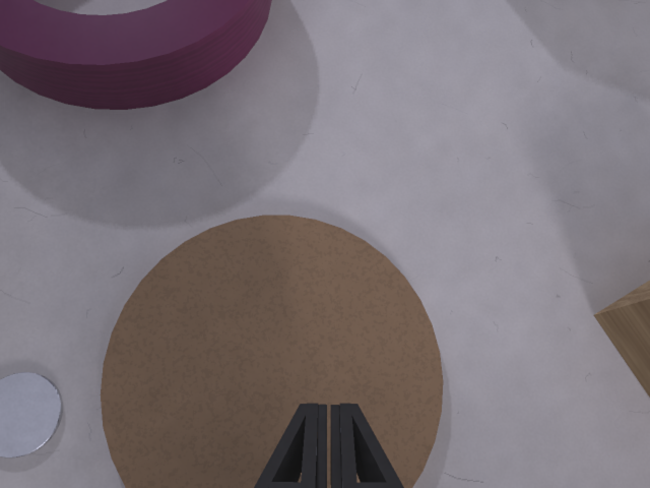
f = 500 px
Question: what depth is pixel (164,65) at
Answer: I'd estimate 15.9 cm.

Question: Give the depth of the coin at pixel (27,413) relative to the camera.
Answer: That's 13.9 cm.

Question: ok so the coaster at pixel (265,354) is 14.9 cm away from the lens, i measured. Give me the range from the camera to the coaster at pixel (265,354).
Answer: The camera is 14.9 cm from the coaster at pixel (265,354).

